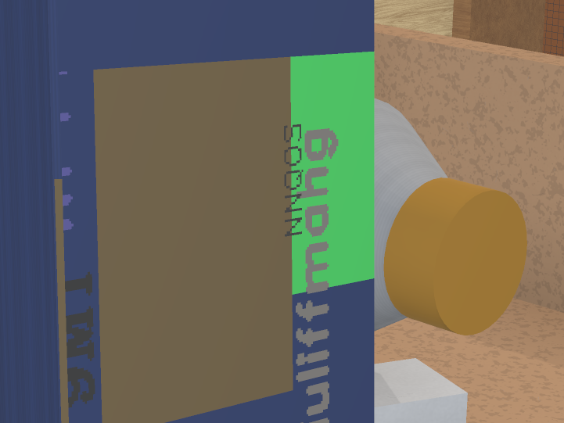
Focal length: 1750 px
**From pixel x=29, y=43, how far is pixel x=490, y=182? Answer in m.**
Around 0.322 meters.

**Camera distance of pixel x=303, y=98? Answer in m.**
I'd say 0.24 meters.

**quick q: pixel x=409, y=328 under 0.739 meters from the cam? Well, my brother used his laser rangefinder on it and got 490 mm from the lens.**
Yes

